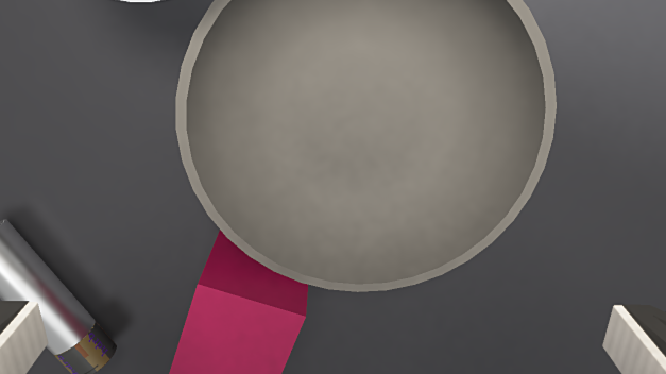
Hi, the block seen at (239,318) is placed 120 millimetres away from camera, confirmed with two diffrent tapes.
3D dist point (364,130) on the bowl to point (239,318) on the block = 55 millimetres.
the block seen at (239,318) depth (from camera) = 120 millimetres.
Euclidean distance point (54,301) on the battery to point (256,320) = 66 millimetres.
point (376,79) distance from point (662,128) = 76 millimetres.
